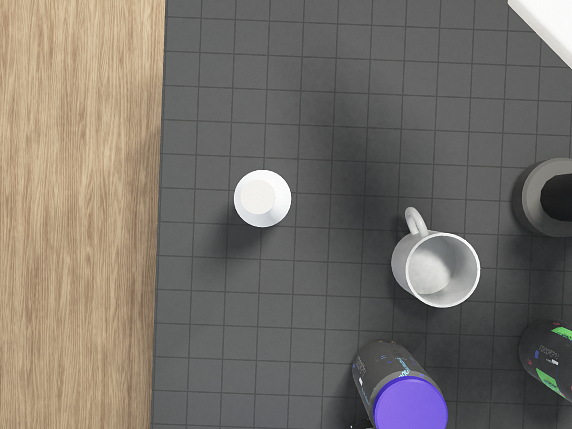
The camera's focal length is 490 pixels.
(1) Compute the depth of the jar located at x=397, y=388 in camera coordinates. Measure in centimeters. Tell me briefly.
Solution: Around 50.9 centimeters.
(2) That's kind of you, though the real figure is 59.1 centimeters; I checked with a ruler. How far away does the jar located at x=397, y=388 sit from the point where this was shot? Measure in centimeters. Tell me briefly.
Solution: Based on your figure, 59.1 centimeters.
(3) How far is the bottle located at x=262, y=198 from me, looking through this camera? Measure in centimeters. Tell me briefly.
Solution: 49.6 centimeters.
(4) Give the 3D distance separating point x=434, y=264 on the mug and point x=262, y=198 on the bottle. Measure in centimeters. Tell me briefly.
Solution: 37.9 centimeters
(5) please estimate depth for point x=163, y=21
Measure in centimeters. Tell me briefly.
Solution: 175.4 centimeters.
